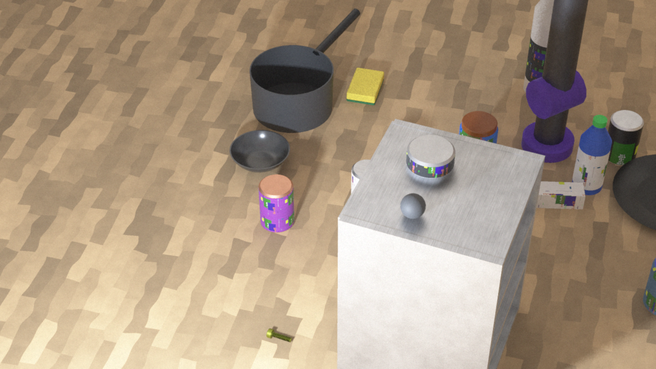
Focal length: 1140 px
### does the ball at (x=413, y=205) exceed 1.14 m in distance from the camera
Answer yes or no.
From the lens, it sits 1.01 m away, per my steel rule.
No.

